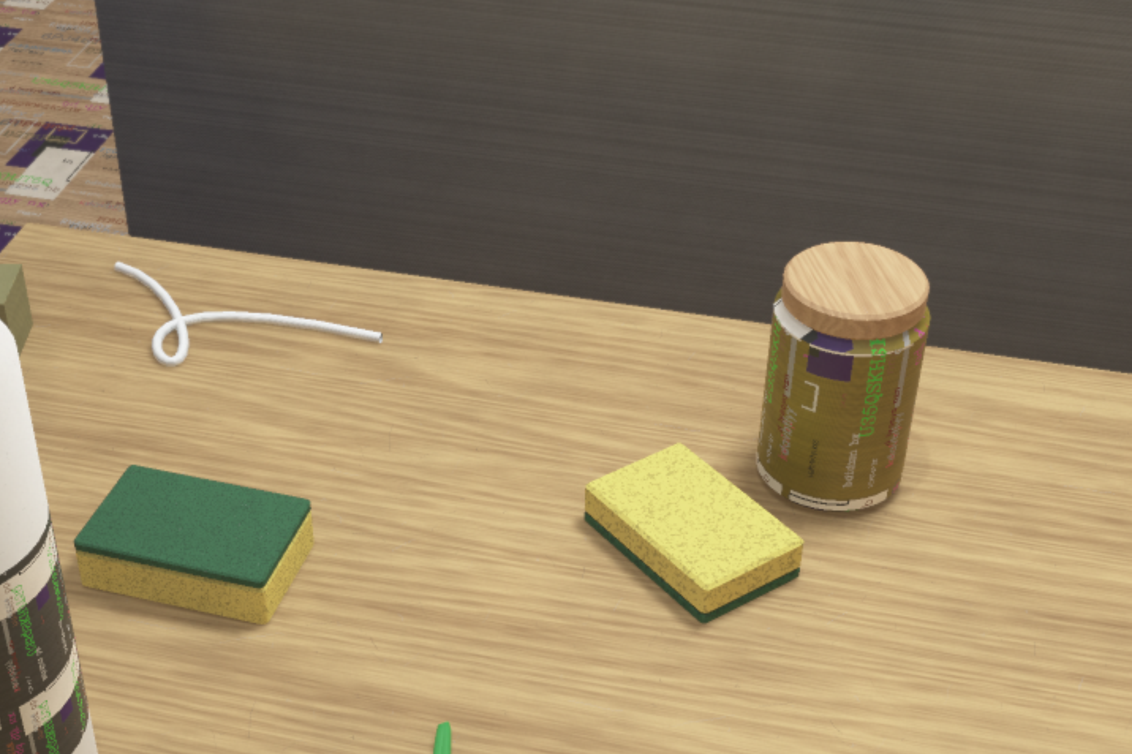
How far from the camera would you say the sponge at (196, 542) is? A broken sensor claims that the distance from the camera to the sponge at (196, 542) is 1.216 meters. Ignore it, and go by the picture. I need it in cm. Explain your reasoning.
True size ~ 11.0 cm
Opposite edges: (89, 519), (300, 565)
Size in pixels = sqrt((300 - 89)**2 + (565 - 519)**2) = 216 px
Focal length ~ 1810 px
Distance = focal length * true size / size in pixels = 1810 * 11.0 / 216 = 92.2 cm
